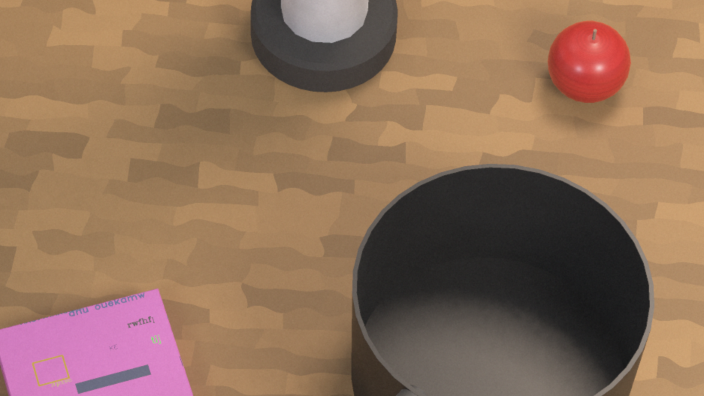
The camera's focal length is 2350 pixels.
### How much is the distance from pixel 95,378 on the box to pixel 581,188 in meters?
I get 0.36 metres.

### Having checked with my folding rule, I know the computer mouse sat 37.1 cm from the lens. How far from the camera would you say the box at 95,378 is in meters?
About 1.62 metres from the camera.

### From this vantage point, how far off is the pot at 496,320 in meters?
1.67 metres from the camera.

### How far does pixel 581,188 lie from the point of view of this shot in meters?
1.61 metres from the camera.

